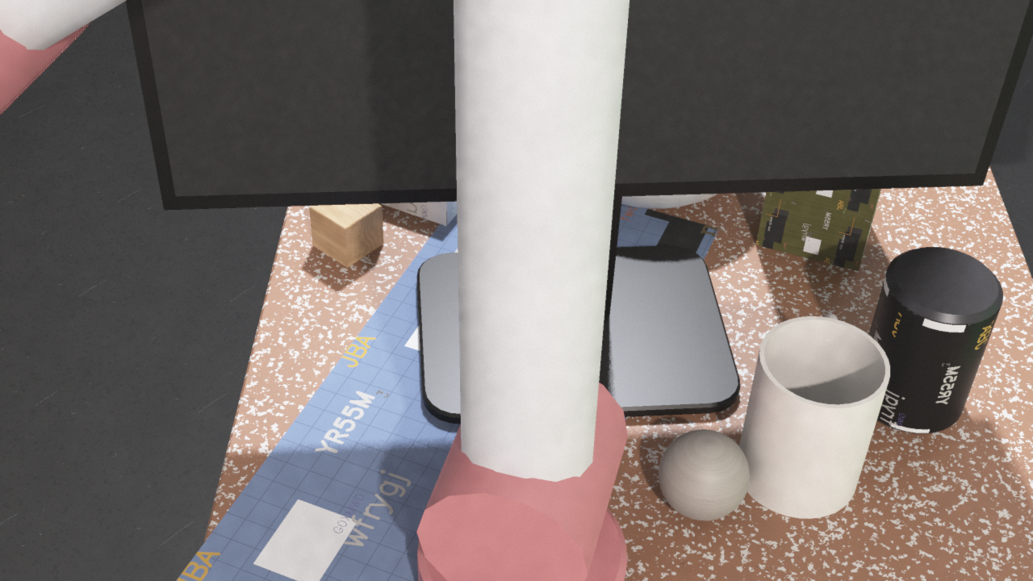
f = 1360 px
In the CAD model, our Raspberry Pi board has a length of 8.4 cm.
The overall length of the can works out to 12.6 cm.
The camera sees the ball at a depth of 82.3 cm.
